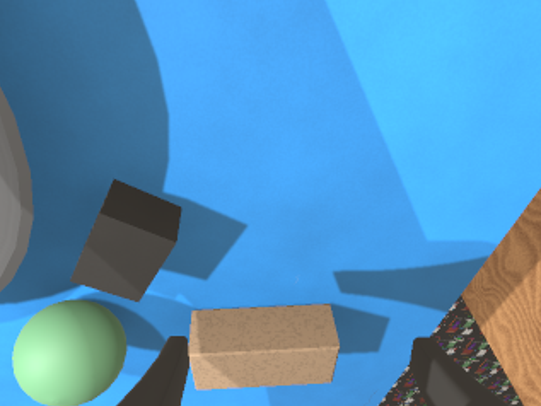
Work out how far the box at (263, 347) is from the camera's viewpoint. 0.152m
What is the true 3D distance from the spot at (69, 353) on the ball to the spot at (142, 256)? 0.045m
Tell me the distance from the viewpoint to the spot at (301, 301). 0.169m
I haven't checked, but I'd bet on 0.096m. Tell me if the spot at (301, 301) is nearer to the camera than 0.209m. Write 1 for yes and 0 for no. 1
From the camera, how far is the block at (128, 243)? 0.118m
